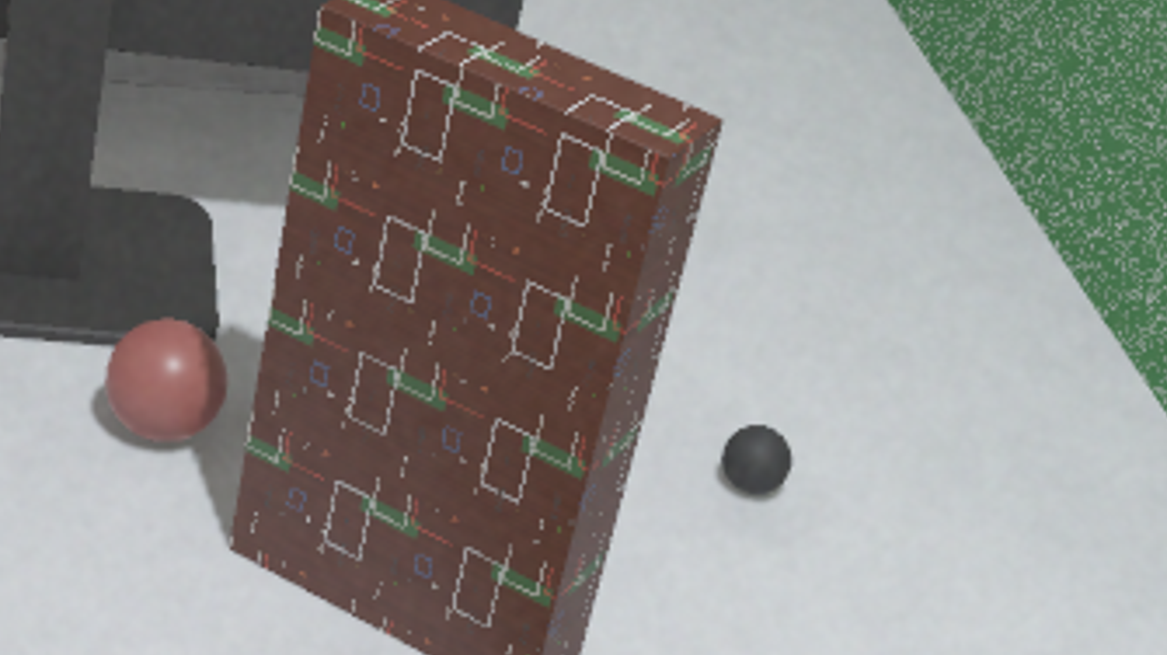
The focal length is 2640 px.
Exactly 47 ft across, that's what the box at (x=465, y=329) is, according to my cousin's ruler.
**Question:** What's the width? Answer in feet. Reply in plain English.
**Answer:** That 47 ft doesn't fit this picture. I'd estimate 0.6 ft.

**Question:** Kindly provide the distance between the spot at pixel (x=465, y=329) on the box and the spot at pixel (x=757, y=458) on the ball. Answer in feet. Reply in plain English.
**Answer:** My estimate is 1 ft.

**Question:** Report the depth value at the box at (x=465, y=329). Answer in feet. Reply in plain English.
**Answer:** Looks like 4.1 ft.

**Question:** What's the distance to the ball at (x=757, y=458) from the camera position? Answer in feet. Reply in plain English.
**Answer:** Maybe 4.9 ft.

